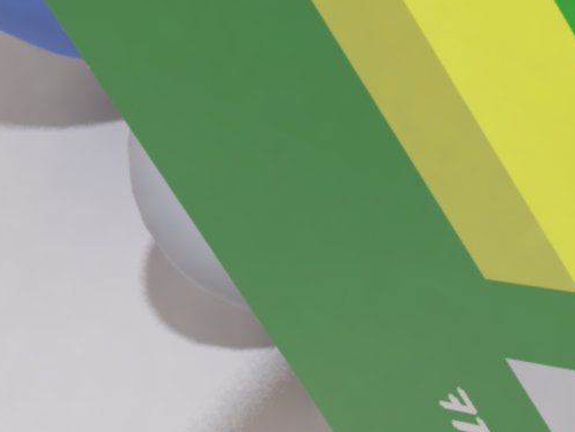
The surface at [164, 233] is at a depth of 23 inches.
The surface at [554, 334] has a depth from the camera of 12.2 inches.
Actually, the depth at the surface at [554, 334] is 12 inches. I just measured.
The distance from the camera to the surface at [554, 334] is 12 inches.
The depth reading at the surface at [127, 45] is 12.8 inches.
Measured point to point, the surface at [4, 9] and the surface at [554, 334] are 15.2 inches apart.
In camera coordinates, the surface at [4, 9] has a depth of 26.6 inches.
